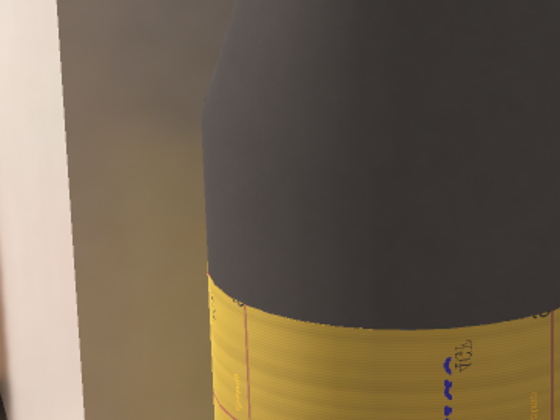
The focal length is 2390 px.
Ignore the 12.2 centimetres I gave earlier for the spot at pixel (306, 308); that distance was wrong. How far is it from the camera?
Roughly 32.5 centimetres
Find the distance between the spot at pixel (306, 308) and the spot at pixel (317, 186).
Roughly 1.8 centimetres
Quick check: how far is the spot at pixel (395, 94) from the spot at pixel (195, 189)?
Roughly 8.2 centimetres
